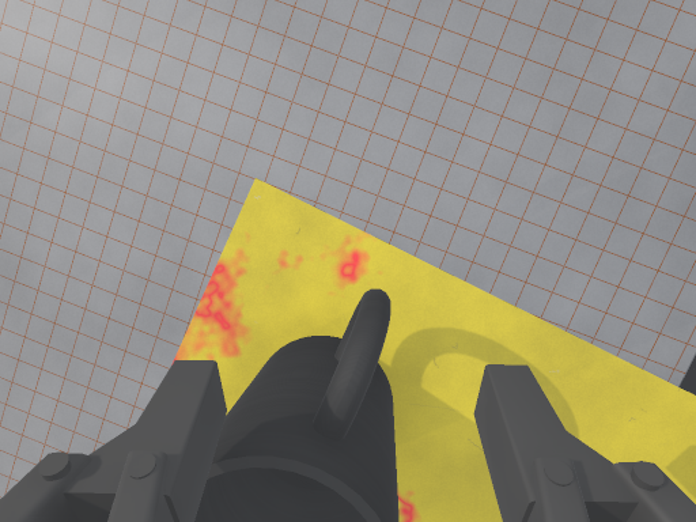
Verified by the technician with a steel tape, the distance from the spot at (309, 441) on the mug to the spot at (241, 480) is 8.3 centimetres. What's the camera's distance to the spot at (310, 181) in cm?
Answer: About 21.7 cm.
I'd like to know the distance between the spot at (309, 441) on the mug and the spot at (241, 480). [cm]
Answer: 8.3 cm.
